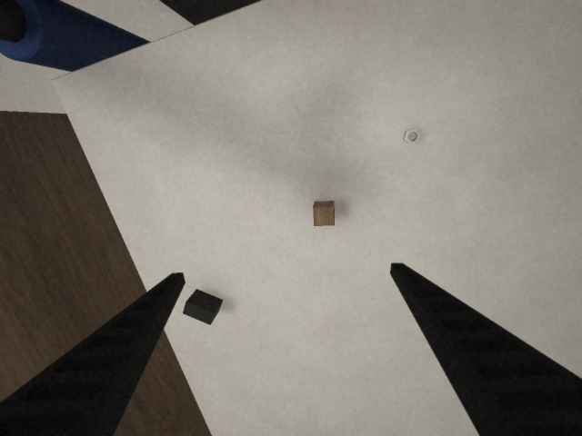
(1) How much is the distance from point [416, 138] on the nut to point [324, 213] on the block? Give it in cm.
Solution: 14
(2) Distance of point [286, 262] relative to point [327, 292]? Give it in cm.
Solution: 7.7
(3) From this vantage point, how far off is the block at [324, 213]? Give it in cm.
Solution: 34.9
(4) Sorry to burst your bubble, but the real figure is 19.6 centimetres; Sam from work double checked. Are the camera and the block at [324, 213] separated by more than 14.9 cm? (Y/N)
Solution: Y
